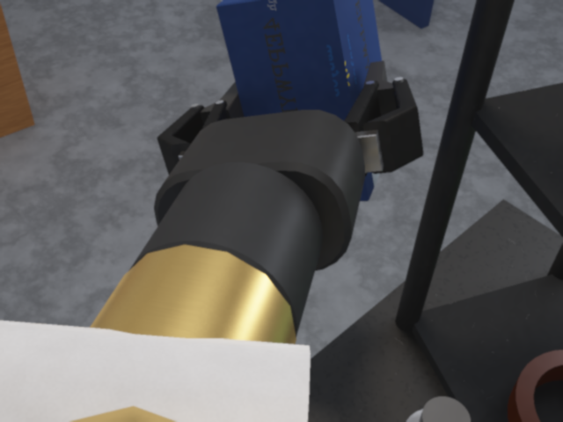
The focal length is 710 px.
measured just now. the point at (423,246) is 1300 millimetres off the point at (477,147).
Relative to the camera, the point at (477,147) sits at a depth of 1739 millimetres.
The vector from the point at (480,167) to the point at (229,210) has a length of 1529 millimetres.
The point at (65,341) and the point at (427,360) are 432 millimetres apart.
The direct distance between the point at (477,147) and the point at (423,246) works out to 1300 millimetres.
